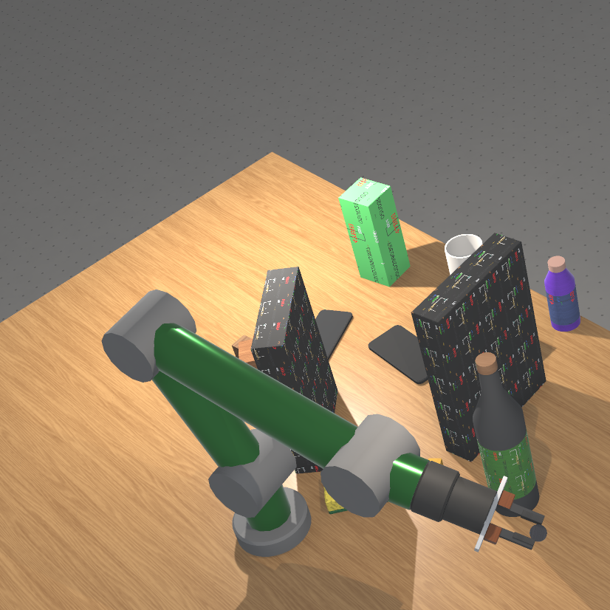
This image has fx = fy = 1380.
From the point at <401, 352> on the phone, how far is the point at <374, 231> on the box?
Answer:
About 0.24 m, straight-line.
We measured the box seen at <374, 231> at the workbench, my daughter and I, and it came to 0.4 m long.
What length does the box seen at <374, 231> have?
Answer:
Using the given value, 0.4 m.
